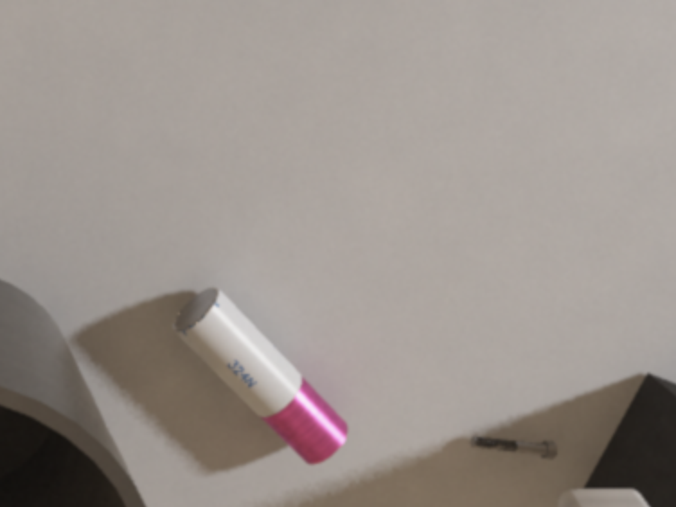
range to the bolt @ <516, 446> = 12 inches
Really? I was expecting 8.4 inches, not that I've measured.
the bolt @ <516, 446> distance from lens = 12 inches
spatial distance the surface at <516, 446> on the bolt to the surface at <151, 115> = 5.1 inches
